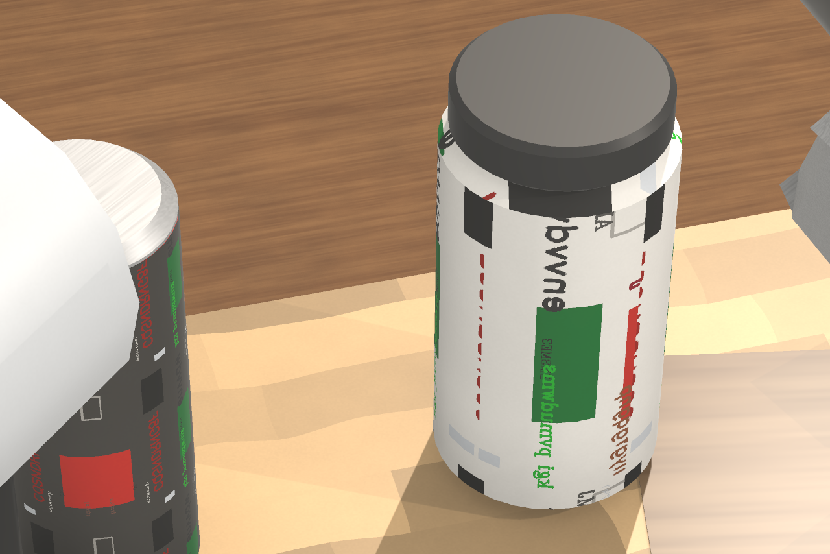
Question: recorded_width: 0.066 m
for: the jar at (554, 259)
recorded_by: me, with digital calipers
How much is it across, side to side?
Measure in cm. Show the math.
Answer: True size: about 6.6 cm (your figure)
So the width is 6.6 cm.
